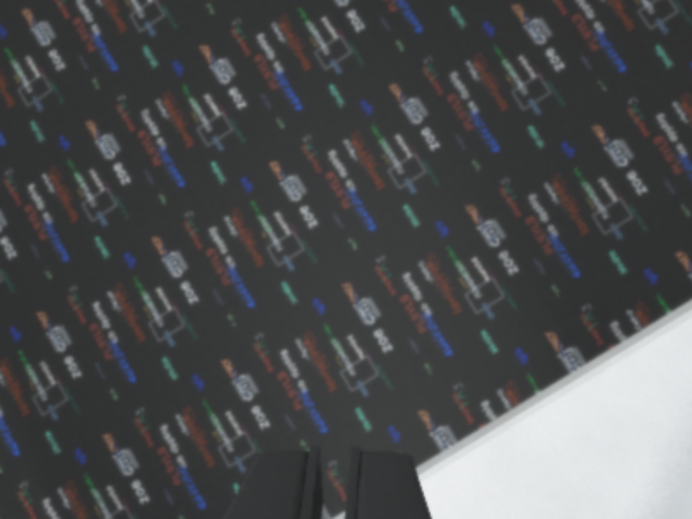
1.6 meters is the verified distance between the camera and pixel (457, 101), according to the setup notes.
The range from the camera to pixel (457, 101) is 1.6 meters.
